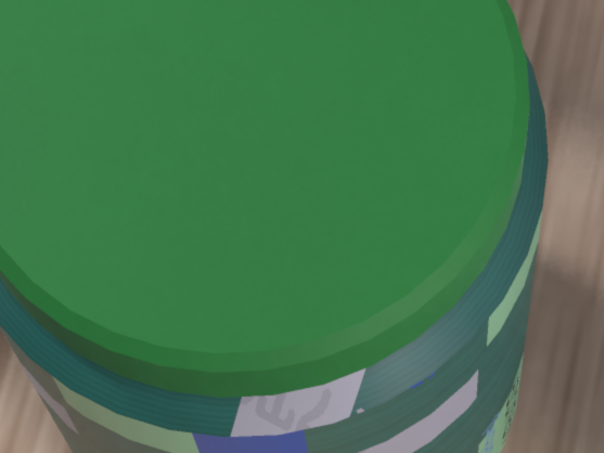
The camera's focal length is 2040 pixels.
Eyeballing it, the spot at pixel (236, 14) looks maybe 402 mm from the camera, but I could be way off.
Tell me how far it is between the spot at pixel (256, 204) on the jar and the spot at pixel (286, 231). roughly 6 mm
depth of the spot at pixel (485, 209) Approximately 275 mm.
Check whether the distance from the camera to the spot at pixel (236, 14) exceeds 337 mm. no
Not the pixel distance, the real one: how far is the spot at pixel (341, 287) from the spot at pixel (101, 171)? 37 mm or so.
